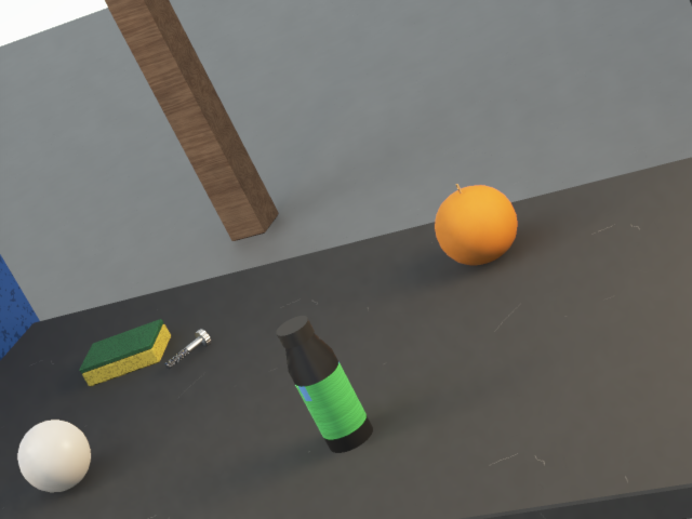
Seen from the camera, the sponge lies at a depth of 1.85 m.
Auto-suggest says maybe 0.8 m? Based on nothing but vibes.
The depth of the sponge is 1.85 m.
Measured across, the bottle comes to 0.04 m.
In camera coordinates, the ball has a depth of 1.64 m.
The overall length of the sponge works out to 0.1 m.
